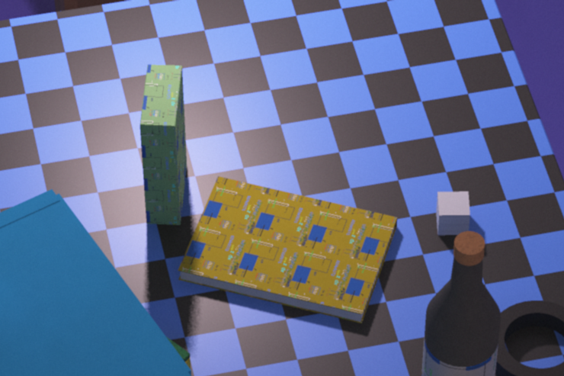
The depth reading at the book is 2.85 m.
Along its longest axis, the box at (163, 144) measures 0.19 m.
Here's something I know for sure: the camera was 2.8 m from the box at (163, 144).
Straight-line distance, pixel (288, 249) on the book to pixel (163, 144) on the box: 0.19 m.
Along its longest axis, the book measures 0.21 m.
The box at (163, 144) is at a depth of 2.8 m.
